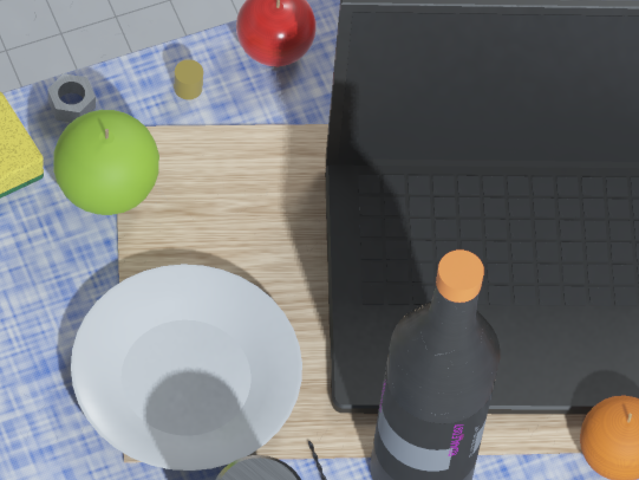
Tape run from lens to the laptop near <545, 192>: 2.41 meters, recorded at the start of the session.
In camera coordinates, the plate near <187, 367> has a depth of 2.34 meters.
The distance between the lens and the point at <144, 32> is 3.16 meters.
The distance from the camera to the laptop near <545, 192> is 2.41 meters.
